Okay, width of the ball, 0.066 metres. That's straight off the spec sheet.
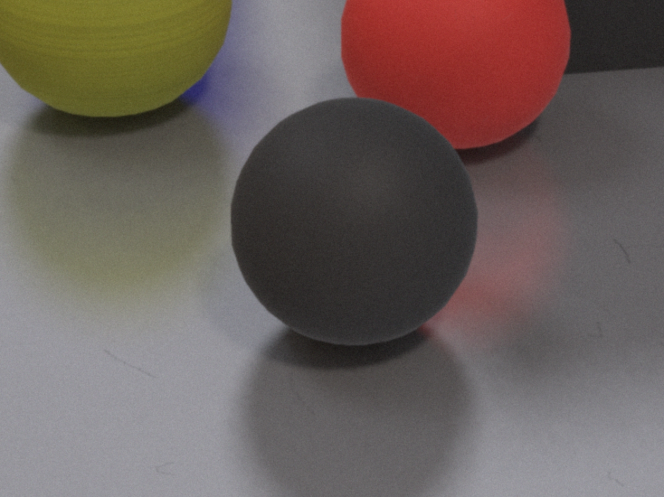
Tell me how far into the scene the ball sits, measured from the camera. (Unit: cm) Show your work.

Physical span ≈ 6.6 cm (as stated)
Endpoints: (231, 221), (477, 221)
Apparent span = 477 - 231 = 246 px
Focal length ≈ 2080 px
Depth = focal length · physical span / apparent span = 2080 · 6.6 / 246 = 55.8 cm
